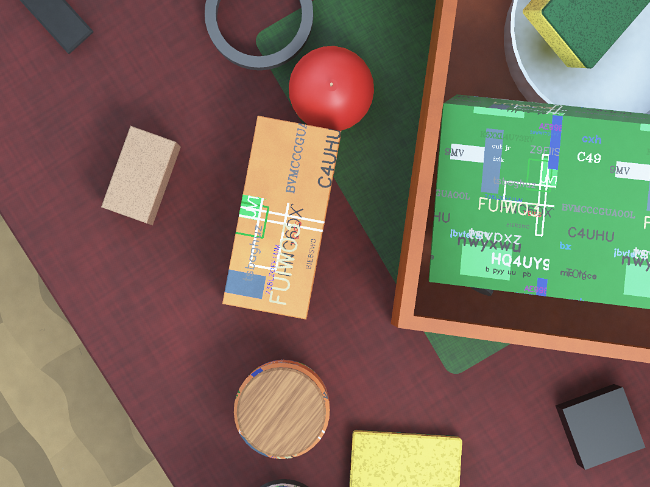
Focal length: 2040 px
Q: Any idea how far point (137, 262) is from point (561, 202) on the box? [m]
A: Approximately 0.4m.
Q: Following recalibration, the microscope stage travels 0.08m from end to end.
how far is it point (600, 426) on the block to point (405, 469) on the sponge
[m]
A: Approximately 0.17m.
